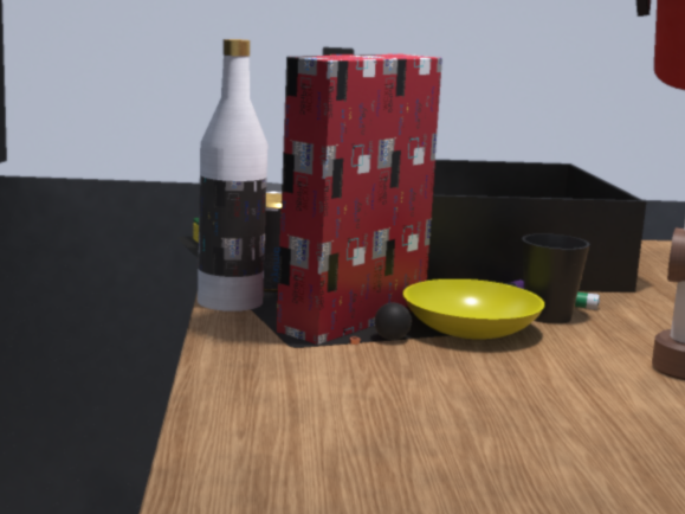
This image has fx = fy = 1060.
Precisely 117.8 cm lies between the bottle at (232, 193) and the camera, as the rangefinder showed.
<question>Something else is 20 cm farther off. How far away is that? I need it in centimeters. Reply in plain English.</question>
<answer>It works out to 137.8 cm.</answer>
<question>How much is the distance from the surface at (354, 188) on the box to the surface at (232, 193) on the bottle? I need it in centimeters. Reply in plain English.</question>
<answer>The straight-line distance between the surface at (354, 188) on the box and the surface at (232, 193) on the bottle is 15.2 cm.</answer>
